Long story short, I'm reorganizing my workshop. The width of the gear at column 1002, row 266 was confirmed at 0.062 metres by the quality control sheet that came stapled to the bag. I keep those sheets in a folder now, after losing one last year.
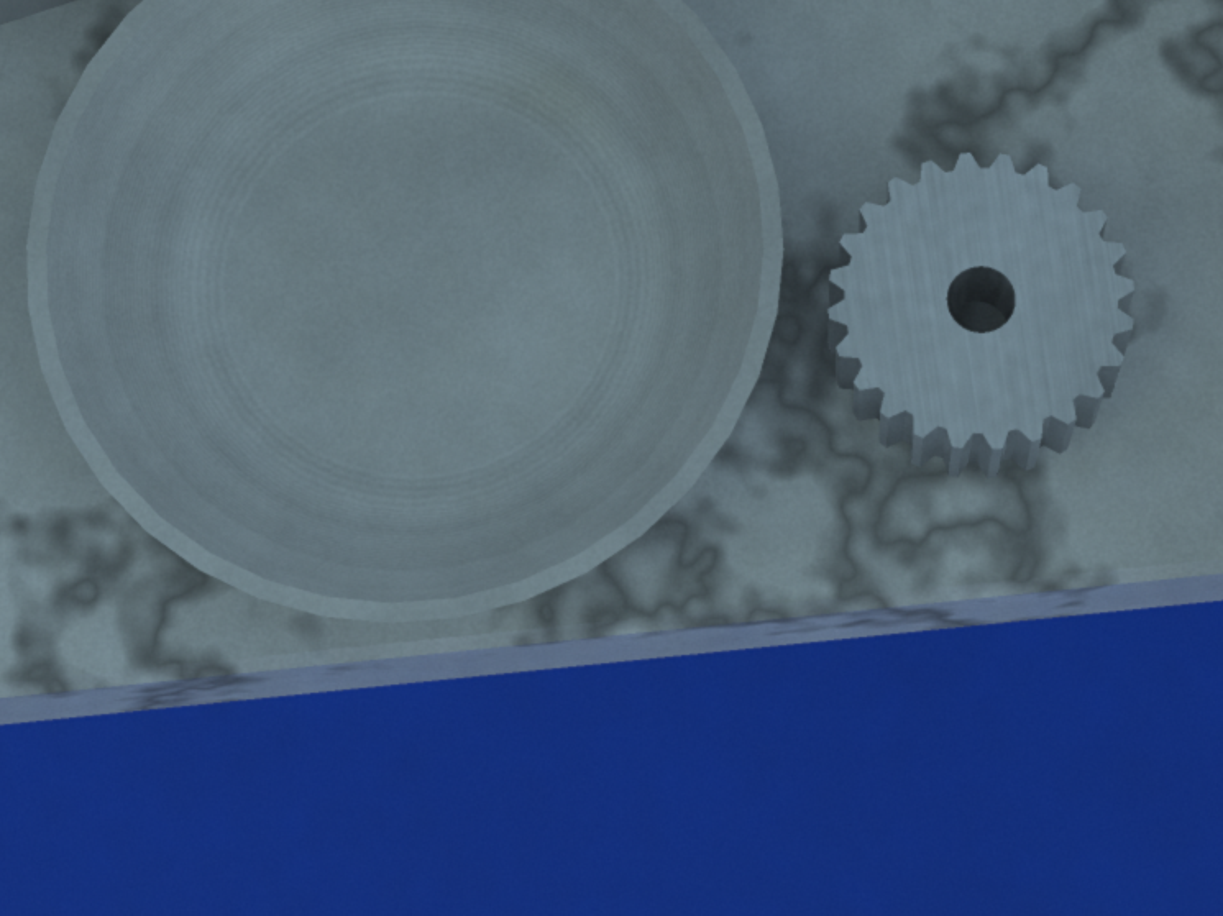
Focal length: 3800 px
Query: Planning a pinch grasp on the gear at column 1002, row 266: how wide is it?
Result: 0.062 metres
